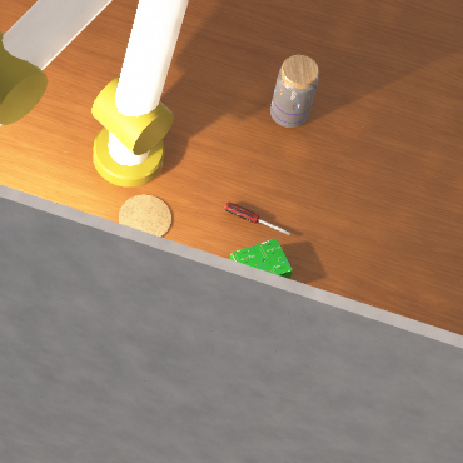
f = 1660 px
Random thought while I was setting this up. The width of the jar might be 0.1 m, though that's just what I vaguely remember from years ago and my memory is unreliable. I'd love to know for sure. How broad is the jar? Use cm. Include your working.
Depth ≈ 308.6 cm
Endpoints: (275, 86), (313, 95)
Size in pixels = √((313 − 275)² + (95 − 86)²) = 39 px
Actual size = depth × size in pixels ÷ focal length = 308.6 × 39 ÷ 1660 = 7.3 cm
